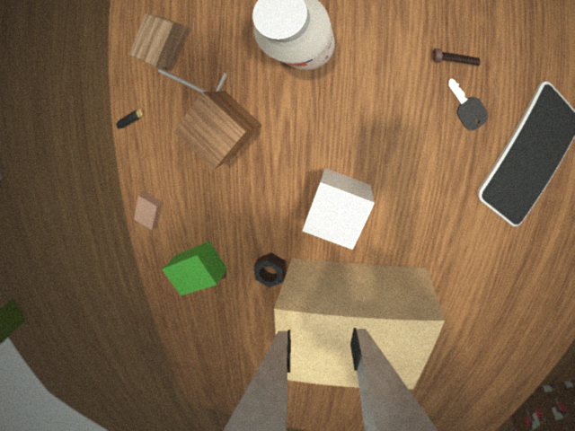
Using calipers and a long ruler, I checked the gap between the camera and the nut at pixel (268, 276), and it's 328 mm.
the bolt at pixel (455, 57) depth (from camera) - 197 mm
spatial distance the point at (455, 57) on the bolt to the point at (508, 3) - 94 mm
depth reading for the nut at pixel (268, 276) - 328 mm
